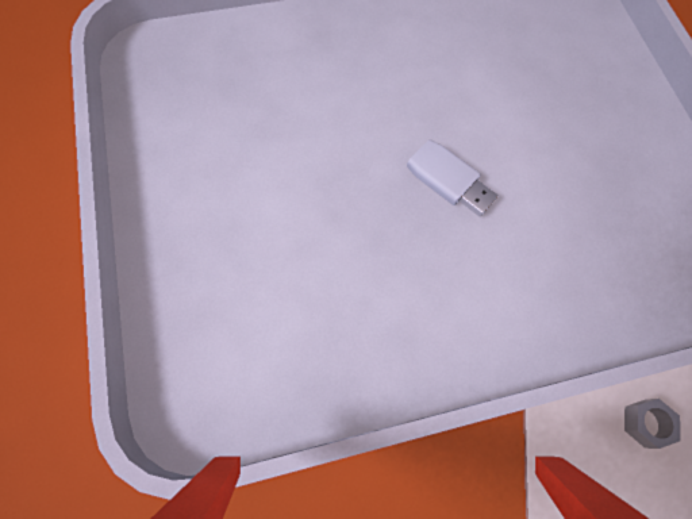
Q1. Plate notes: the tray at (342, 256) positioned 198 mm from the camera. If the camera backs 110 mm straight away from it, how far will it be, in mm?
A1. 308 mm

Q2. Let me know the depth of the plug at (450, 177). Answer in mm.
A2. approx. 205 mm

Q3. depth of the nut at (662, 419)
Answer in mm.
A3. approx. 179 mm

